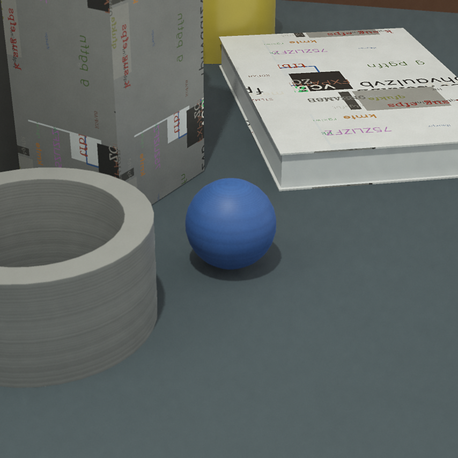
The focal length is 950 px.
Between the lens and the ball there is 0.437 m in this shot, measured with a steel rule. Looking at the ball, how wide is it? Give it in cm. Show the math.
Distance ≈ 43.7 cm (as stated)
Edges: (185, 223), (275, 223)
Size in the image = 275 − 185 = 90 px
Real size = distance × size in the image ÷ focal length = 43.7 × 90 ÷ 950 = 4.1 cm
